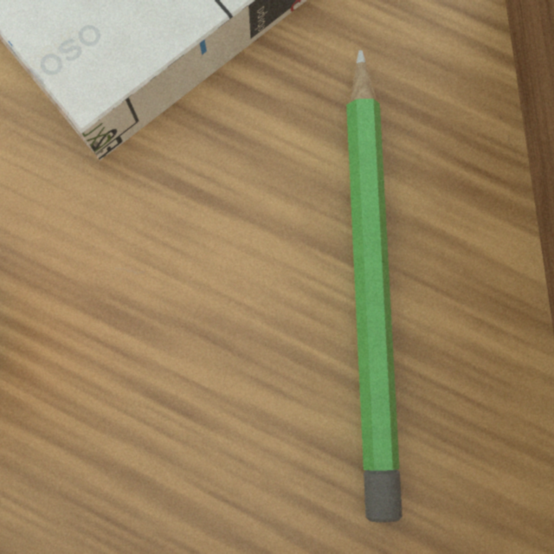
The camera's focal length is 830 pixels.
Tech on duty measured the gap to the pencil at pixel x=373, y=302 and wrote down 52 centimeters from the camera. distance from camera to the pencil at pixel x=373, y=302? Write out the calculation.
Distance = 52.0 cm (your figure)
Answer: 52.0 cm
